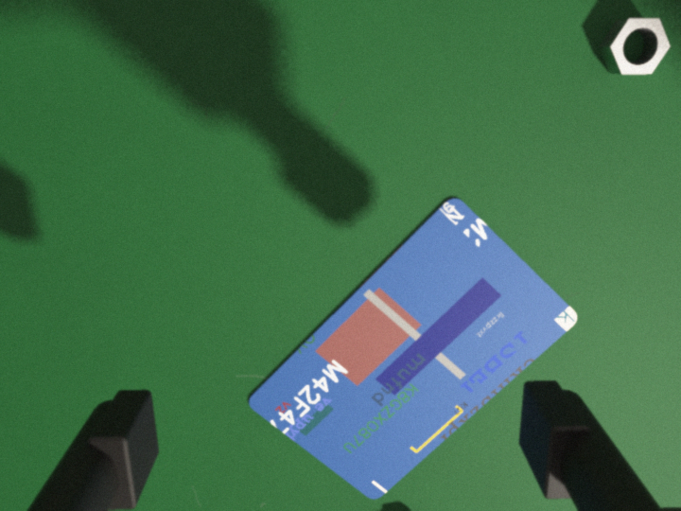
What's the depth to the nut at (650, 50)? Approximately 0.153 m.
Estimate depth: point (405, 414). Approximately 0.186 m.
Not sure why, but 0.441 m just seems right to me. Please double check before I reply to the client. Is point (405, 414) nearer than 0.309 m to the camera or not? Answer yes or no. Yes.
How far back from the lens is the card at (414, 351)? Approximately 0.179 m.
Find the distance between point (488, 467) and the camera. Approximately 0.194 m.
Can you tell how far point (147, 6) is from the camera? Approximately 0.148 m.
